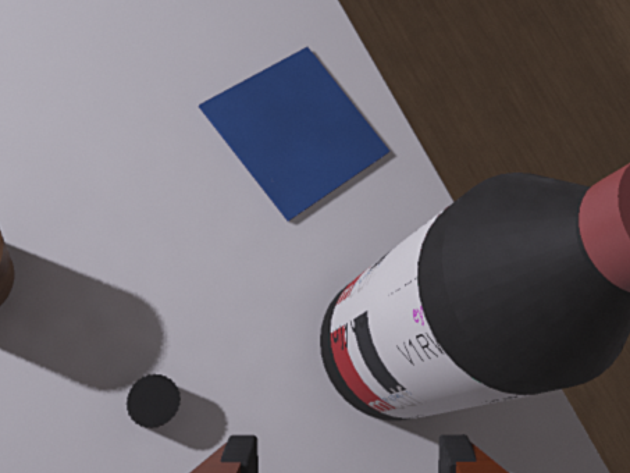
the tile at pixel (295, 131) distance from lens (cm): 30.9
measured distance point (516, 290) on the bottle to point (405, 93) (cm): 129.1
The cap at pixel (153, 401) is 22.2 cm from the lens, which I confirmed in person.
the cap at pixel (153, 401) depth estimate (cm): 22.2
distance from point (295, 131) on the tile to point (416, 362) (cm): 12.9
